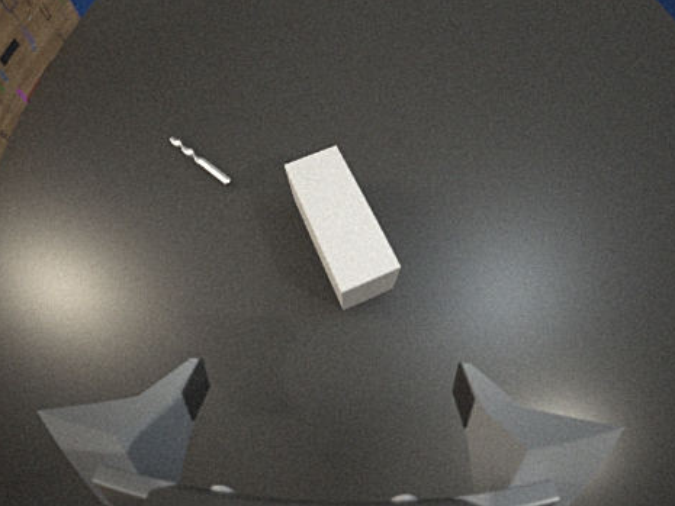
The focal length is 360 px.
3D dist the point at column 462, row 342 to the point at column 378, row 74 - 20.7 cm.
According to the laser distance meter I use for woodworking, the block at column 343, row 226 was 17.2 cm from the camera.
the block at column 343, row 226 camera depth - 17.2 cm.
